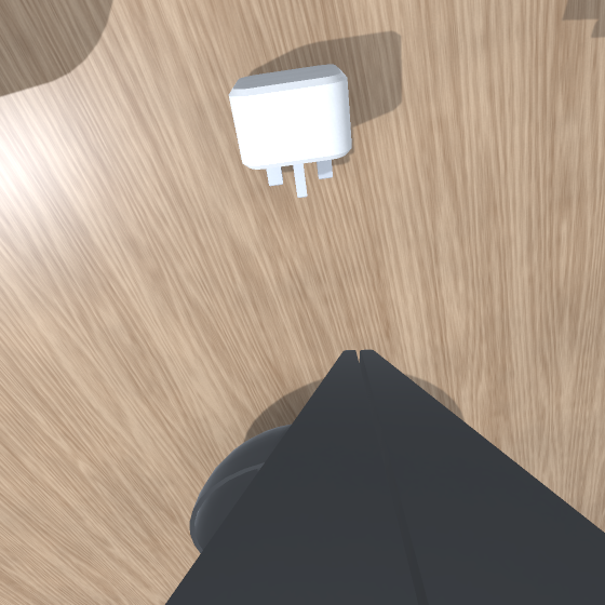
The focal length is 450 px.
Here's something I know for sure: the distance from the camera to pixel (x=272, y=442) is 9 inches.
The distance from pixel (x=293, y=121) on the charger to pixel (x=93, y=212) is 4.1 inches.
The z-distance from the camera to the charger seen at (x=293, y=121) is 5.6 inches.
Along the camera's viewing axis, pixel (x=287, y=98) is 5.5 inches out.
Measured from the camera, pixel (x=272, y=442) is 9 inches away.
